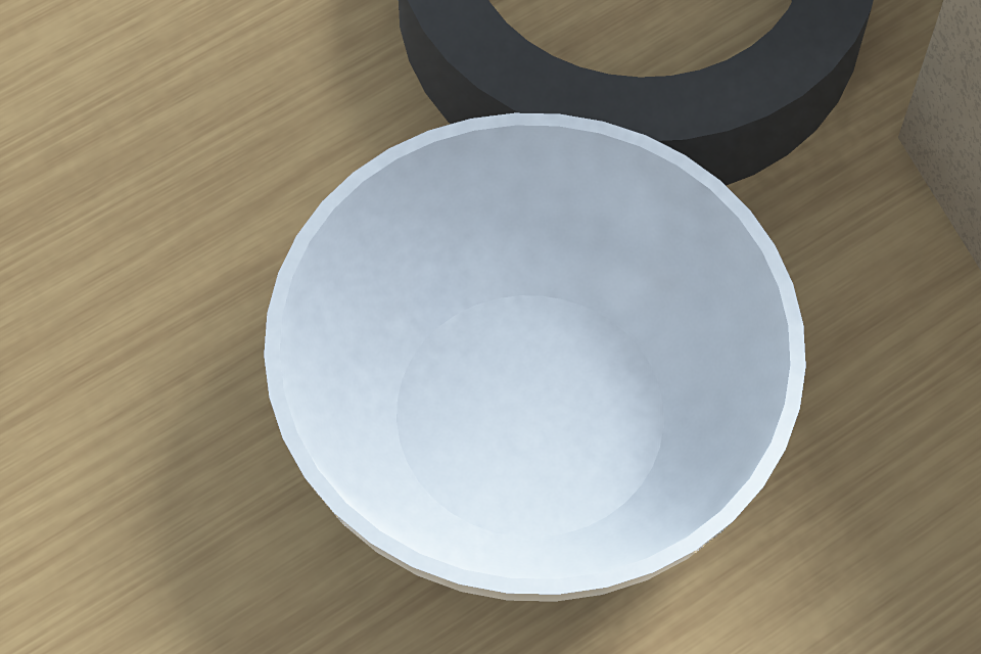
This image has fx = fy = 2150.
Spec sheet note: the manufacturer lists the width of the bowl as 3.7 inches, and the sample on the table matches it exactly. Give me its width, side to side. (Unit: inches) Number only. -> 3.7
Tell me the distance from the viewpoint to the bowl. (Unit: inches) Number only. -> 16.1
